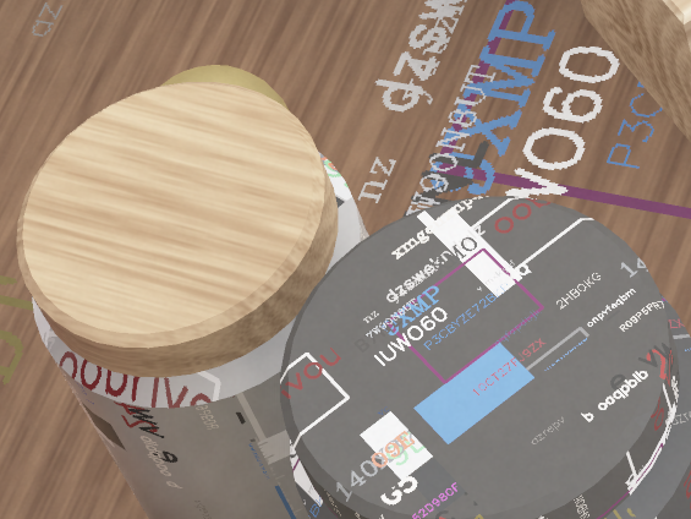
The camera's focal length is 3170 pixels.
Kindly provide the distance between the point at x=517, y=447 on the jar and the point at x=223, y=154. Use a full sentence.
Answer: A string stretched from the point at x=517, y=447 on the jar to the point at x=223, y=154 would measure 0.123 meters.
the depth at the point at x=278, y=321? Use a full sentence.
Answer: The distance from the camera to the point at x=278, y=321 is 0.618 meters.
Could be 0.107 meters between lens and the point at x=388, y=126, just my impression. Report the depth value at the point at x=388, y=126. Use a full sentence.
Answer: In camera coordinates, the point at x=388, y=126 has a depth of 0.774 meters.
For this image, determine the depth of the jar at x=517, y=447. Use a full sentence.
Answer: The range from the camera to the jar at x=517, y=447 is 0.534 meters.
